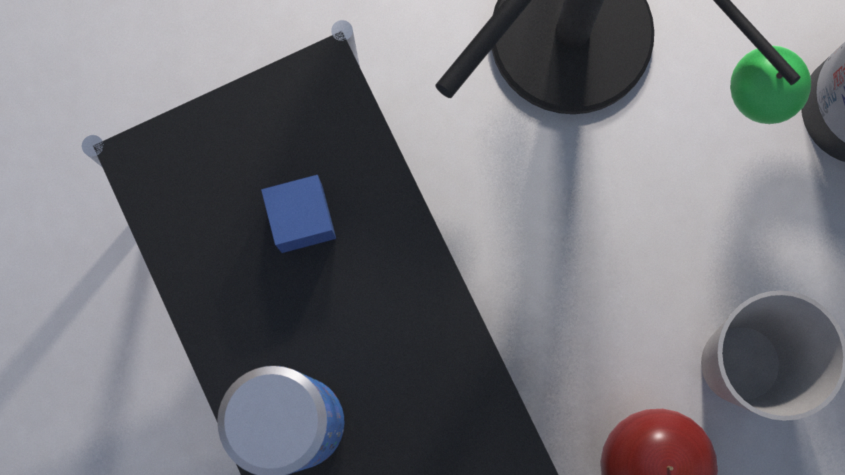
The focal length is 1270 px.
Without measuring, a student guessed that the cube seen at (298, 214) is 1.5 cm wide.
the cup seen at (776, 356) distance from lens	93.6 cm.
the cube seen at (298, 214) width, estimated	3.4 cm.
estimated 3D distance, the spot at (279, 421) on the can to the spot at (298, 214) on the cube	15.5 cm.
